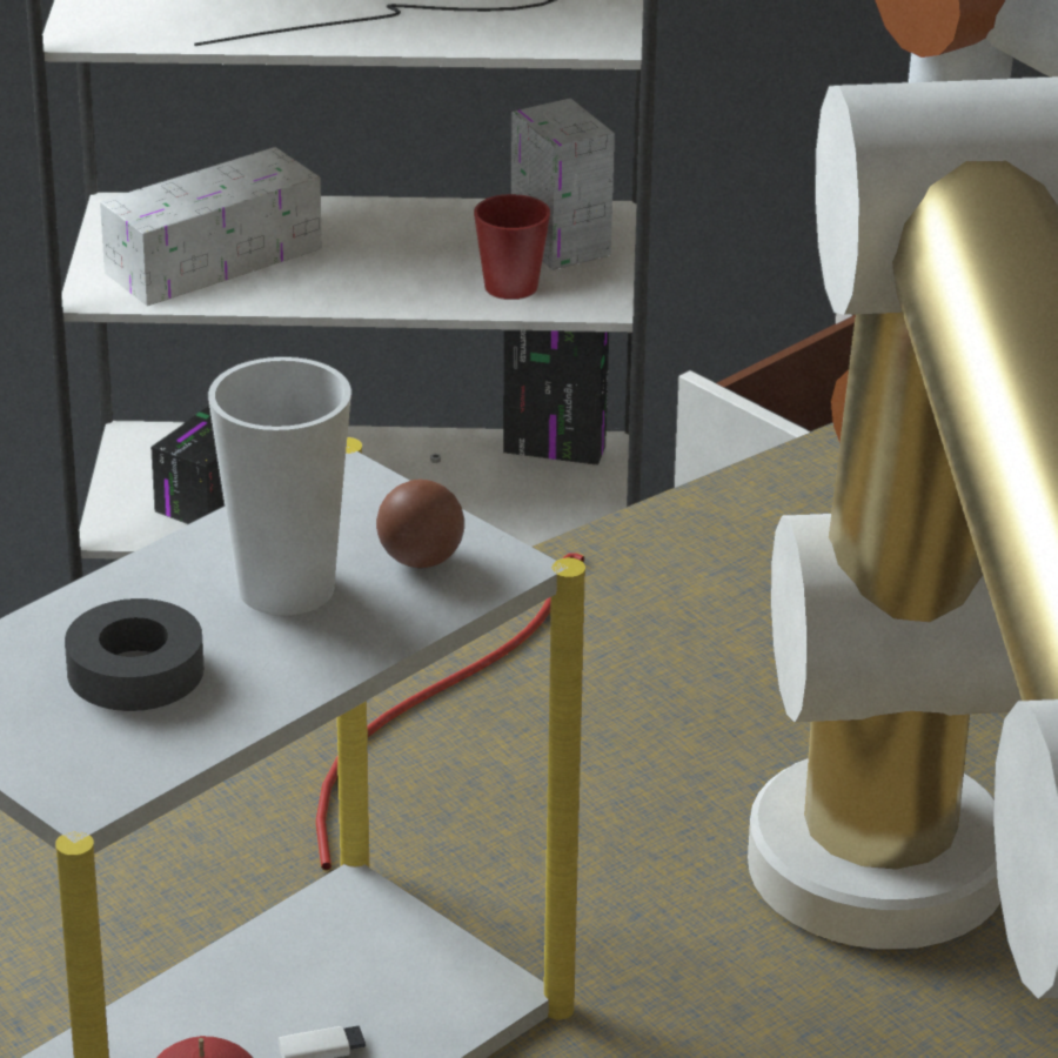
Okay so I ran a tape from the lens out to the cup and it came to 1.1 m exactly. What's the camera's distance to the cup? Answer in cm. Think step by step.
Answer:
Distance ~ 110.0 cm (from the question)
Answer: 110.0 cm
